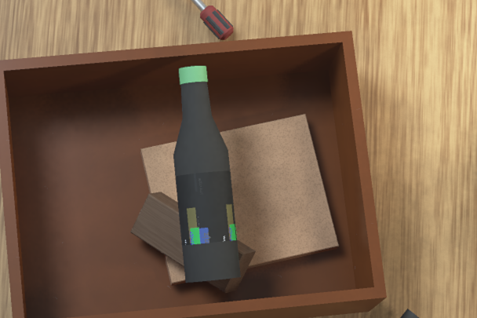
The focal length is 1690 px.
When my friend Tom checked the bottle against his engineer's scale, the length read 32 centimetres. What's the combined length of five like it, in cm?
That would be 160 centimetres.
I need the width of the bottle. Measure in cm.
The width of the bottle is 8 centimetres.
